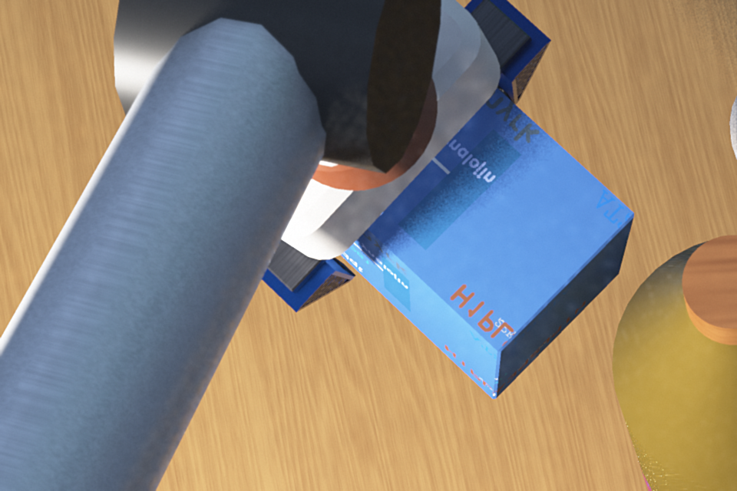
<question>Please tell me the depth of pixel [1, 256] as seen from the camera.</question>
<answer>1.199 meters</answer>
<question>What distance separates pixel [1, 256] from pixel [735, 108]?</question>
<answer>0.336 meters</answer>
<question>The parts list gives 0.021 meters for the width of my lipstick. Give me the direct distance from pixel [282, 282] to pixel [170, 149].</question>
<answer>0.23 meters</answer>
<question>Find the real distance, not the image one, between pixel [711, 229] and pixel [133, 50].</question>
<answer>0.554 meters</answer>
